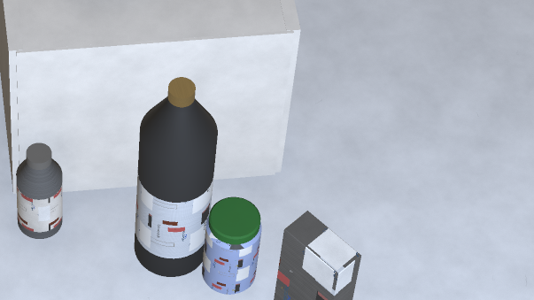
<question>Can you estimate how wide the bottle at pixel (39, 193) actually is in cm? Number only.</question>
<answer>5</answer>
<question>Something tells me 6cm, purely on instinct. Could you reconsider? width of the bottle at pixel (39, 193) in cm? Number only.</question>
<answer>5</answer>
